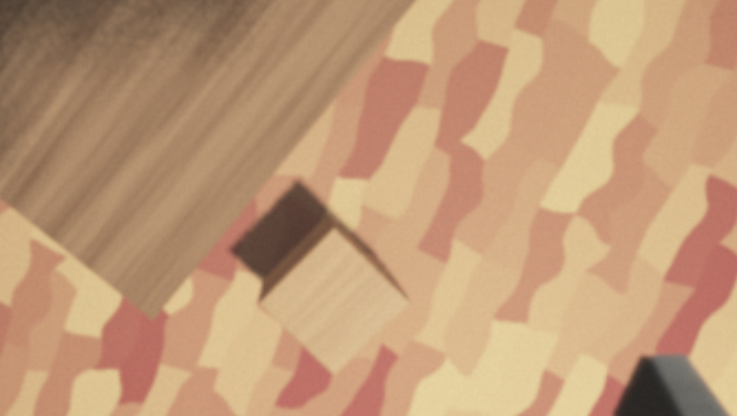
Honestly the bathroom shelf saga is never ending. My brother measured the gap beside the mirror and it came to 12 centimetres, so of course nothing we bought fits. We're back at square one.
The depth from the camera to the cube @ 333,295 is 25 centimetres.
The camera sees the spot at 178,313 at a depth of 28 centimetres.
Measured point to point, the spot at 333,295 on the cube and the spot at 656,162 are 12 centimetres apart.
